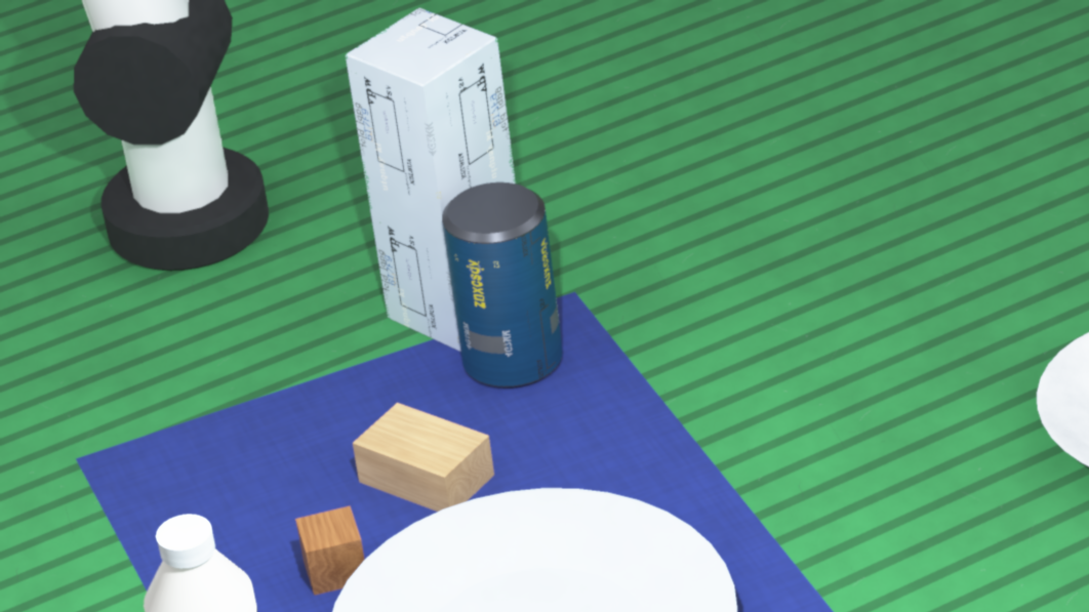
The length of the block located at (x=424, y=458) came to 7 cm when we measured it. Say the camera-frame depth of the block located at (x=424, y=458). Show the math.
Physical span ≈ 7.0 cm, as given
Opposite edges: (360, 436), (486, 482)
Span in pixels = √((486 - 360)² + (482 - 436)²) = 134 px
Focal length ≈ 3210 px
Distance from the camera = focal length × physical span / span in pixels = 3210 × 7.0 / 134 = 167.7 cm
